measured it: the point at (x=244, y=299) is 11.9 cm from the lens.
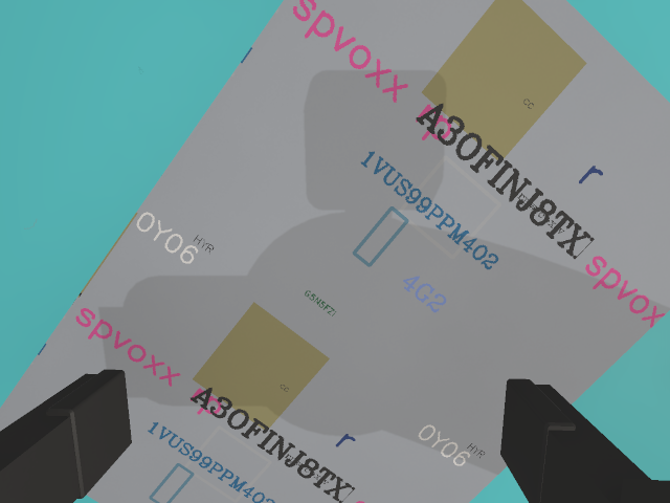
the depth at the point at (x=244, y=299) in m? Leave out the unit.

0.119

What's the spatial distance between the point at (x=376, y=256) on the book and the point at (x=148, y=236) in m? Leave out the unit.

0.077

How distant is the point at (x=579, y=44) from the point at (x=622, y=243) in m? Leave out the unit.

0.065

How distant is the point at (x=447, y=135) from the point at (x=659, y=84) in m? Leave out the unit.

0.092

